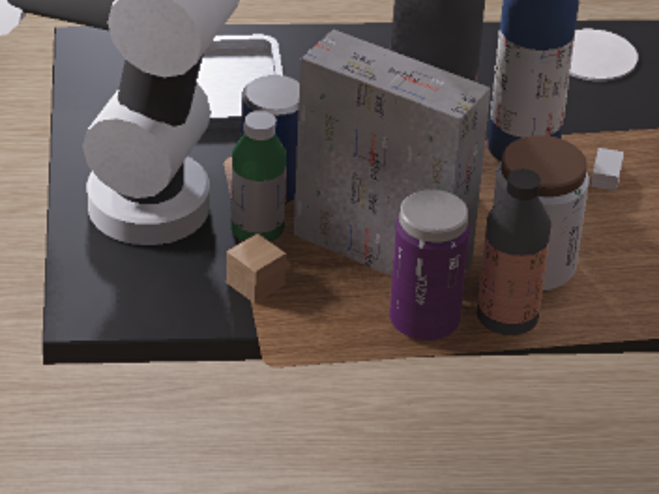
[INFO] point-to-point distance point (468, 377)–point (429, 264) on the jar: 1.01 m
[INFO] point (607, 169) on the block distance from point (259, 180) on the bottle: 0.38 m
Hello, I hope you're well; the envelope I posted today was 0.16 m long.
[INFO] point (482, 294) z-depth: 2.08 m
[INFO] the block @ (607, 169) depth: 2.26 m
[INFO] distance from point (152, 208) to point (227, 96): 0.25 m
